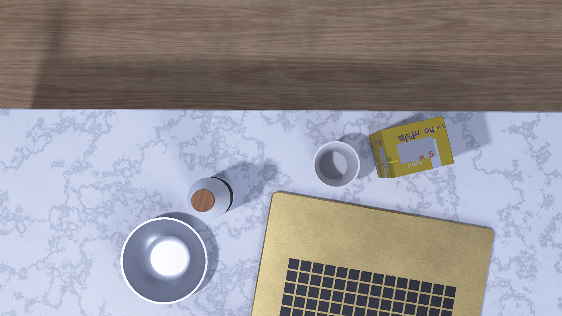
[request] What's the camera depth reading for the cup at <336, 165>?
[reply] 138cm.
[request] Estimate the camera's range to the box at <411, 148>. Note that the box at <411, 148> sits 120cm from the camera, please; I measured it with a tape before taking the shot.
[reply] 120cm.
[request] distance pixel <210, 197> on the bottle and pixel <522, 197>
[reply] 52.2cm.
